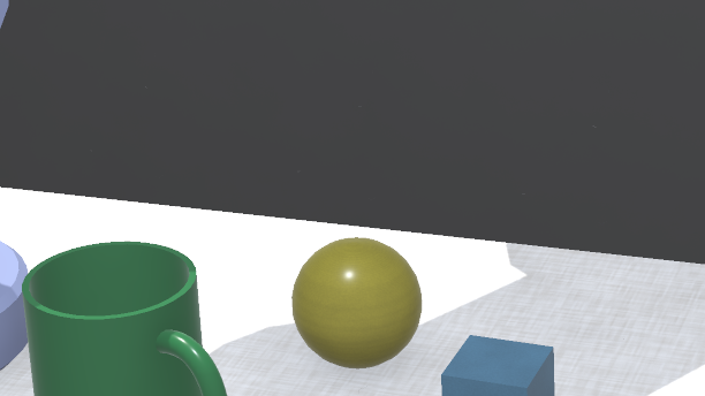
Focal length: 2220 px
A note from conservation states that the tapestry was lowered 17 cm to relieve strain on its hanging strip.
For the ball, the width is 6 cm.
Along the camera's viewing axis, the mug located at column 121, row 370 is 91 cm out.
